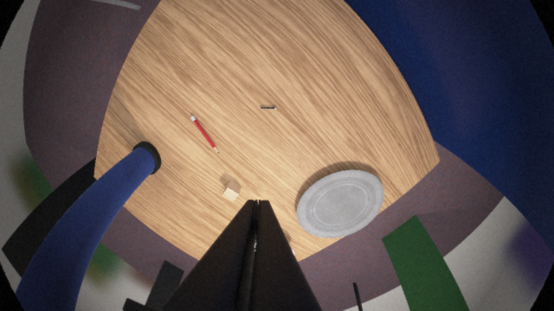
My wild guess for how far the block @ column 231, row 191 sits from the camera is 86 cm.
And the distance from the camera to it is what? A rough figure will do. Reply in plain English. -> Roughly 40 cm from the viewpoint.
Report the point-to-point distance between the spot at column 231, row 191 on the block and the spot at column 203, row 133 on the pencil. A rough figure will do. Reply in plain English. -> I'd say 14 cm.
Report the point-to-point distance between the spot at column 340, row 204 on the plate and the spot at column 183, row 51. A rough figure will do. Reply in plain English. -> About 51 cm, straight-line.
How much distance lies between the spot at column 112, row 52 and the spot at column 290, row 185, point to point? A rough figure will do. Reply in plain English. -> Close to 181 cm.
